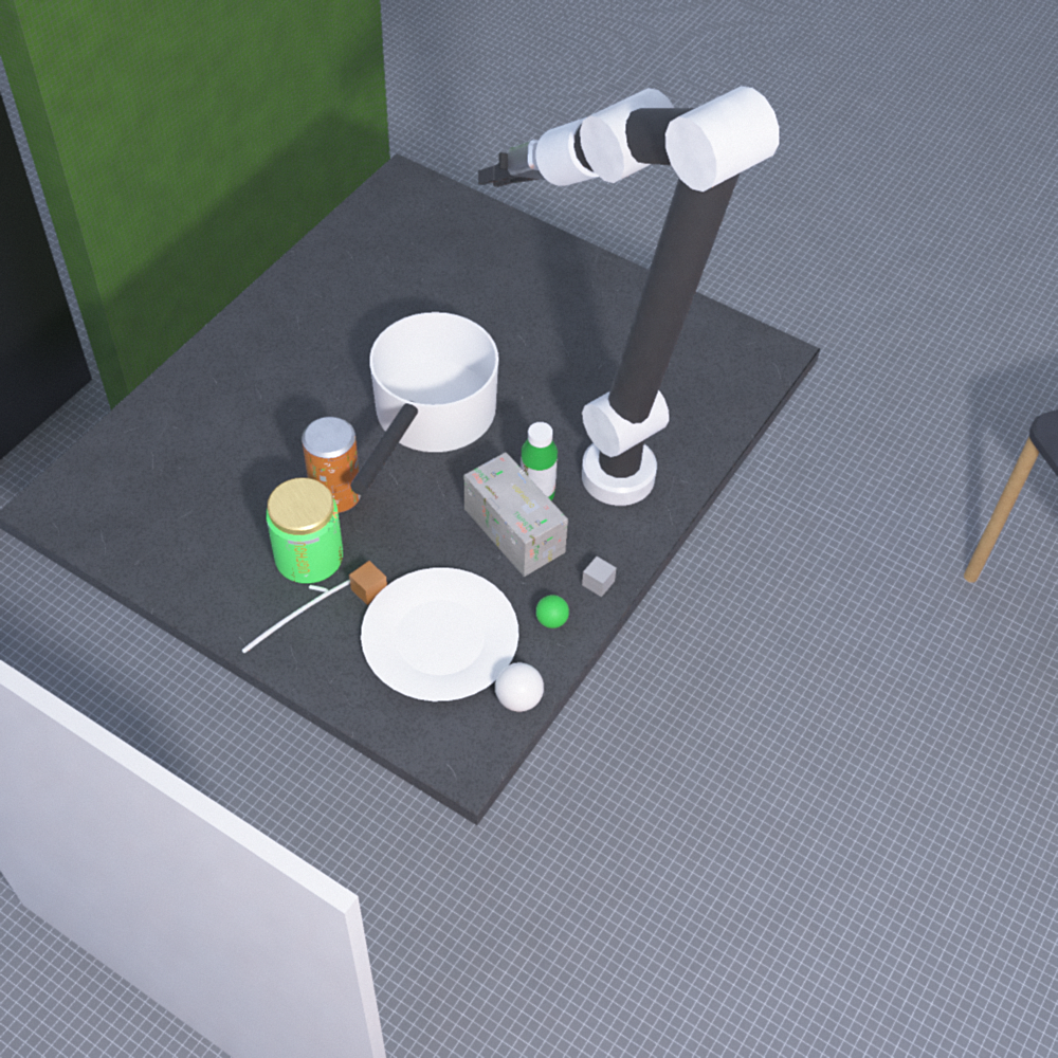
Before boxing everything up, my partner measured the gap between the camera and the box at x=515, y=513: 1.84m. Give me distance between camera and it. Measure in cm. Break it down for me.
Distance from the camera ≈ 184.0 cm (as stated)
There's nothing to calculate: the depth is 184.0 cm.
